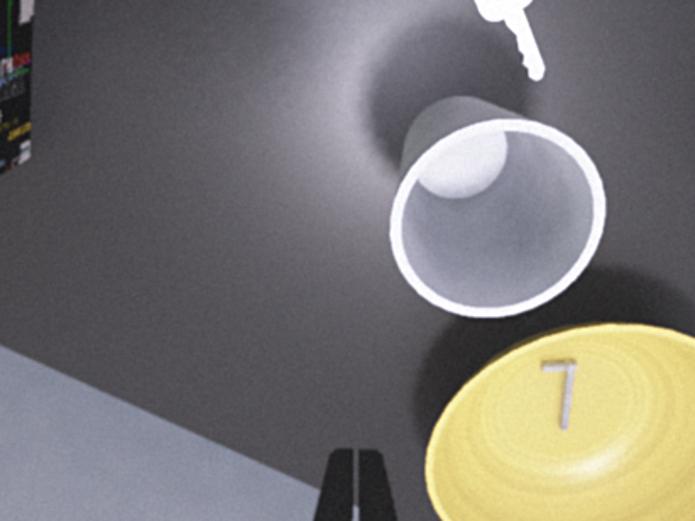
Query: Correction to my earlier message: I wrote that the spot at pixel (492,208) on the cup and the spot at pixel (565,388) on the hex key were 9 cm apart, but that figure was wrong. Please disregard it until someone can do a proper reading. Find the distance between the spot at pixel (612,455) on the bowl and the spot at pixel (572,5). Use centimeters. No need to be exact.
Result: The direct distance between the spot at pixel (612,455) on the bowl and the spot at pixel (572,5) works out to 24 cm.
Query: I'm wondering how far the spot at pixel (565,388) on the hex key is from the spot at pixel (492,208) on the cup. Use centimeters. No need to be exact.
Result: Measured in 3D, the distance from the spot at pixel (492,208) on the cup to the spot at pixel (565,388) on the hex key is 12 cm.
